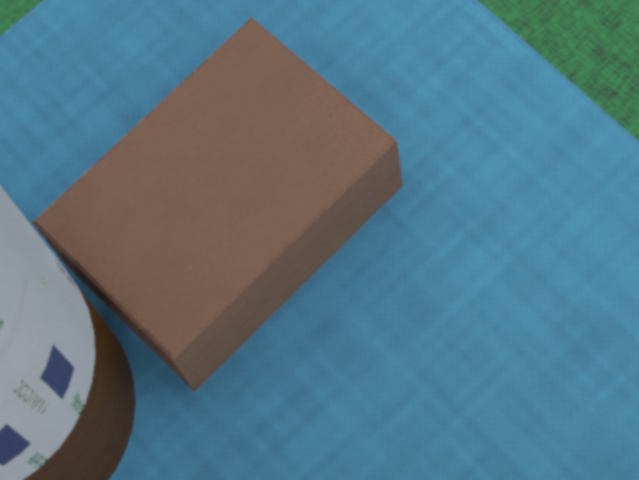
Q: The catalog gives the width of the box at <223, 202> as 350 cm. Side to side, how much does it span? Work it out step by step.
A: 350 cm can't be right, so I'll go by the picture.
Depth ≈ 34.5 cm
Opposite edges: (111, 309), (334, 89)
Size in the image = √((334 - 111)² + (309 - 89)²) = 313 px
Focal length ≈ 1540 px
Physical size = depth × size in the image / focal length = 34.5 × 313 / 1540 = 7.0 cm
